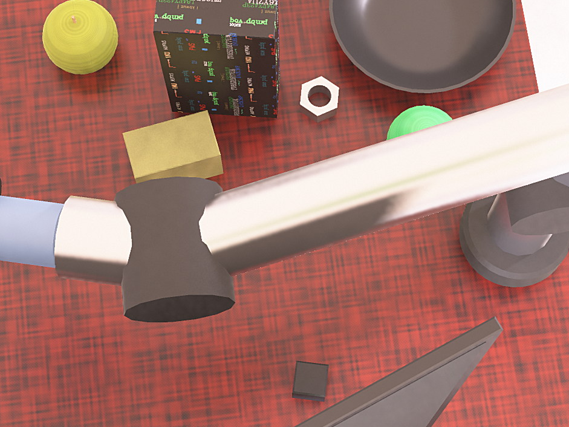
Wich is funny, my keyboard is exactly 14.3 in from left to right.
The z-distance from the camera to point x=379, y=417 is 28.7 in.
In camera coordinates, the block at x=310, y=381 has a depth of 41.9 in.
